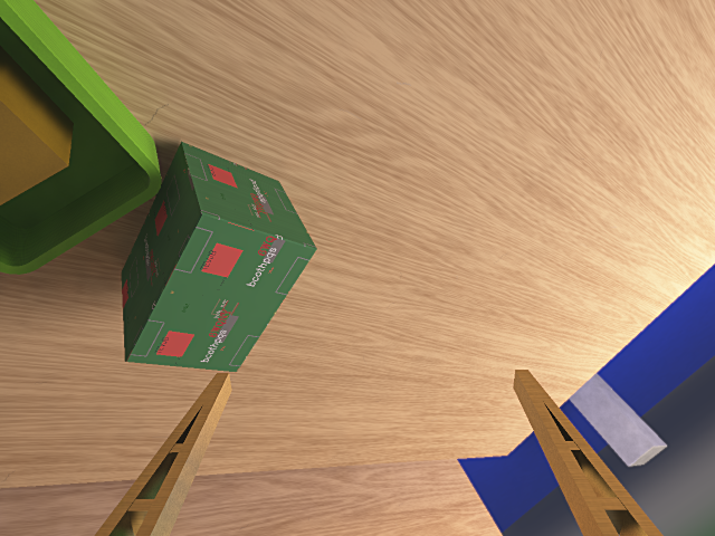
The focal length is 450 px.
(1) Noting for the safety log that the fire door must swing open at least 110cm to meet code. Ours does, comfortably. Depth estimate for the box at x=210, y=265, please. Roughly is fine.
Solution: 26cm.
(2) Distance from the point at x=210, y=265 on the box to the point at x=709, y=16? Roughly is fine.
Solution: 50cm.
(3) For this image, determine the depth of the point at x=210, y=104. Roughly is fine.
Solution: 30cm.
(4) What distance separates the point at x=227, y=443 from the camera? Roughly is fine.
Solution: 55cm.
